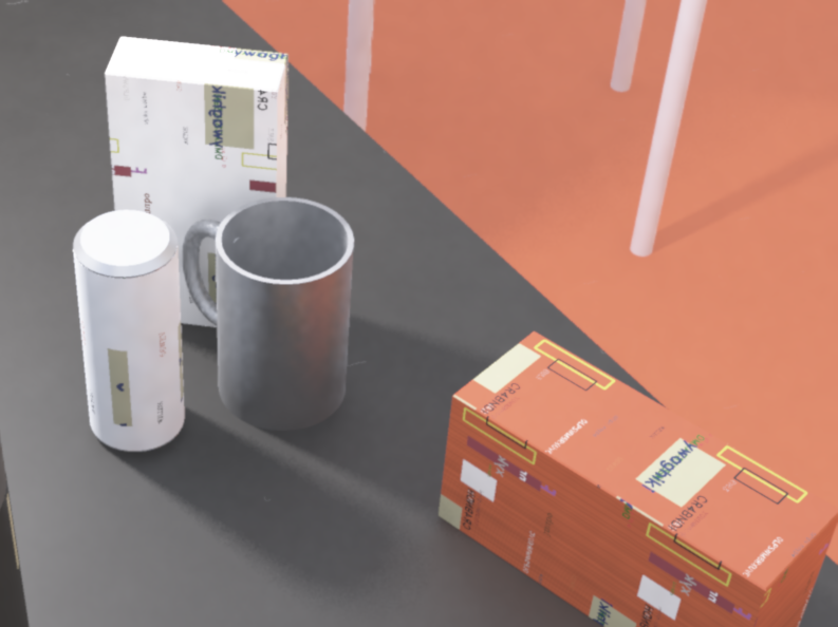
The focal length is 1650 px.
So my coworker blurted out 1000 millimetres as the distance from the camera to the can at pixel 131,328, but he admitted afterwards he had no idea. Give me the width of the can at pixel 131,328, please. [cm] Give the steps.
Distance from the camera ≈ 86.4 cm
Edges: (81, 335), (180, 326)
Size in pixels = √((180 − 81)² + (335 − 326)²) = 99 px
Actual size = distance from the camera × size in pixels / focal length = 86.4 × 99 / 1650 = 5.2 cm
